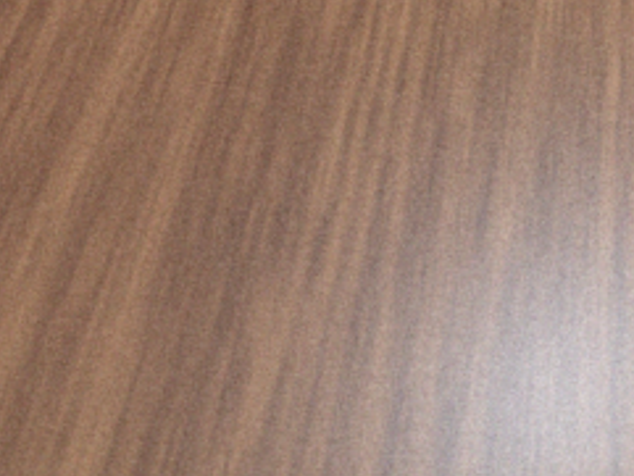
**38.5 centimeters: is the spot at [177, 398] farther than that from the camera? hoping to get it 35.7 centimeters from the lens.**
No

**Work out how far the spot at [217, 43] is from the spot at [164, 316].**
Around 8.6 centimeters

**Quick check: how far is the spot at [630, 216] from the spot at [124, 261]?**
Around 12.4 centimeters

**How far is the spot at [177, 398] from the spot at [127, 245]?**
Around 3.9 centimeters

